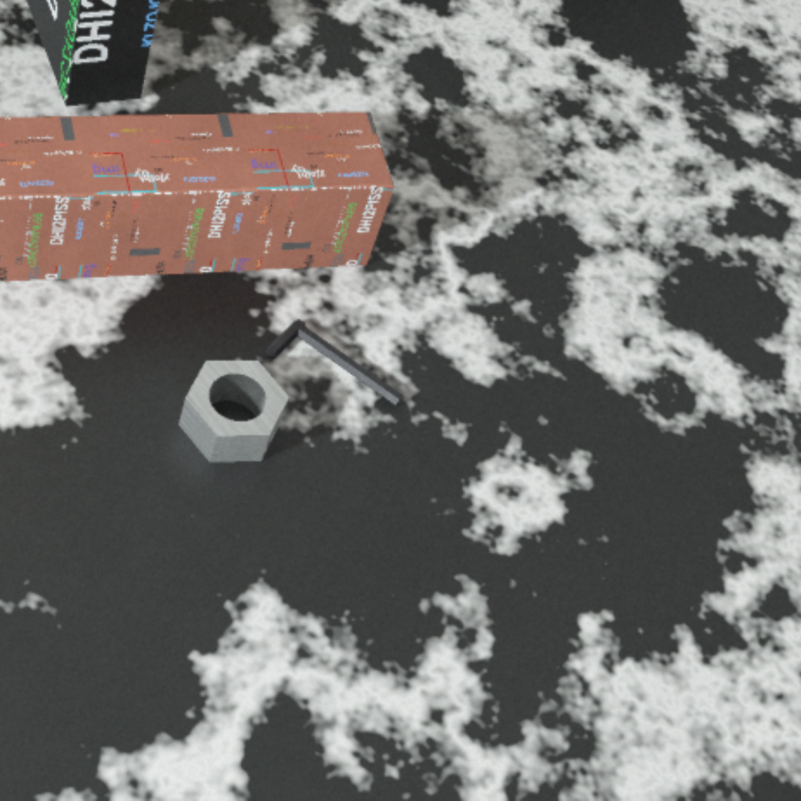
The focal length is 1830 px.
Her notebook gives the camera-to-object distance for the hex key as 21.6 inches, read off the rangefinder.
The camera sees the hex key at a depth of 21.6 inches.
